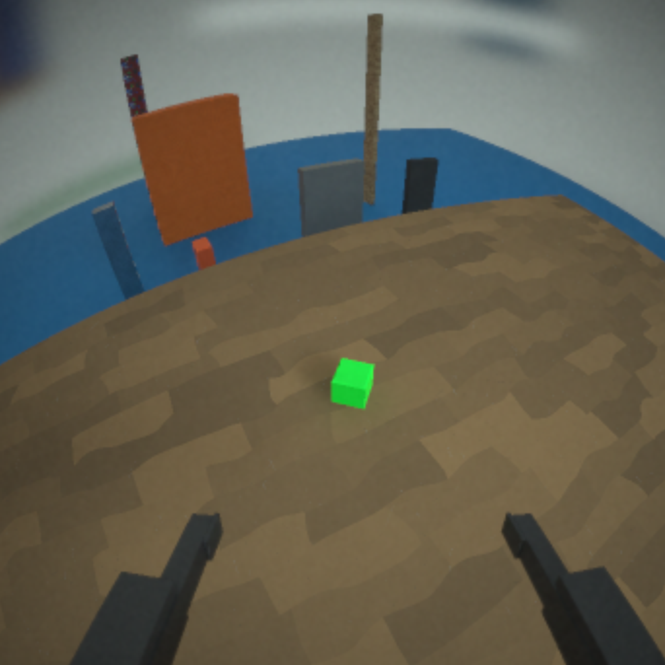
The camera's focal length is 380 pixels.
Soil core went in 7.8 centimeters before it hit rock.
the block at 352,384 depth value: 28 centimeters.
